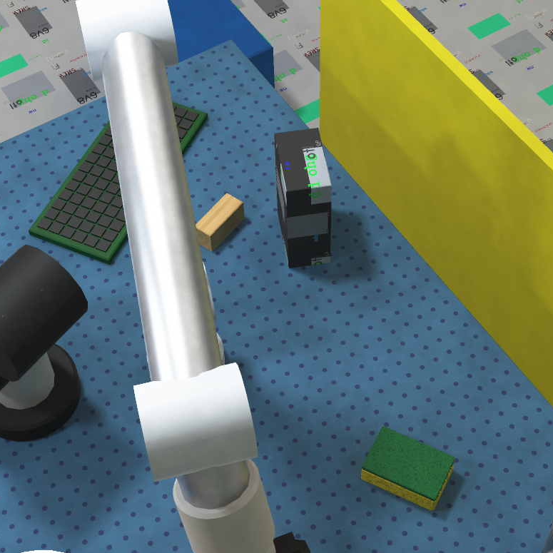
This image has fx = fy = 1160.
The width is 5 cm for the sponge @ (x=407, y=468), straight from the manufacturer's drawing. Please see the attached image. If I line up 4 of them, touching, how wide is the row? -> 20 cm.
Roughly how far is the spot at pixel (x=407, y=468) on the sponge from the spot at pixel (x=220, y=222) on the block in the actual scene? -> 32 cm.
